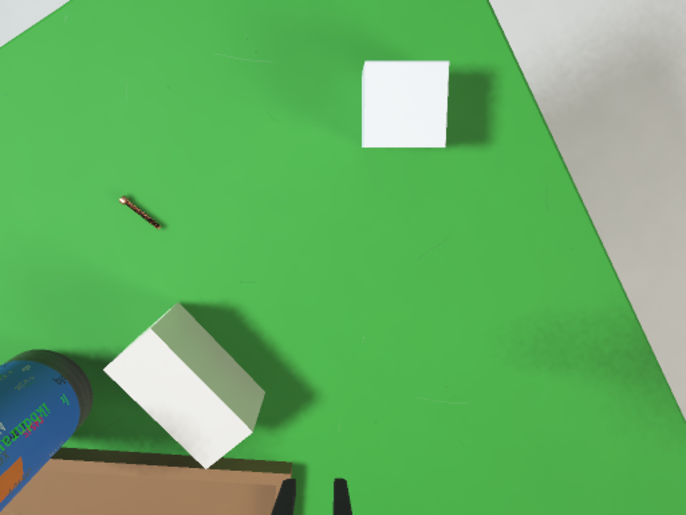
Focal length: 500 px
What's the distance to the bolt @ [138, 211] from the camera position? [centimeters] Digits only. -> 25.9
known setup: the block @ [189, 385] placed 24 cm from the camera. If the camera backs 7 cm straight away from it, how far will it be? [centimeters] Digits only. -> 31
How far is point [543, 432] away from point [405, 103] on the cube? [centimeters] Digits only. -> 20.5
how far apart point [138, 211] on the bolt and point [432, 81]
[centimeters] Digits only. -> 16
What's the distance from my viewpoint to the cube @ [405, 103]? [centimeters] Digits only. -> 21.6
